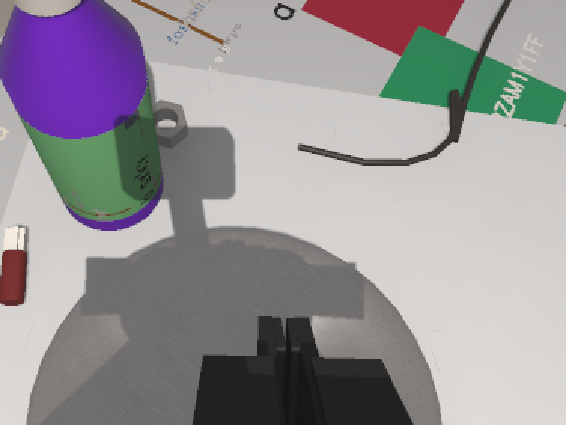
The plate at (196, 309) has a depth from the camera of 13.9 inches.
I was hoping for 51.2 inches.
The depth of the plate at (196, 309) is 13.9 inches.
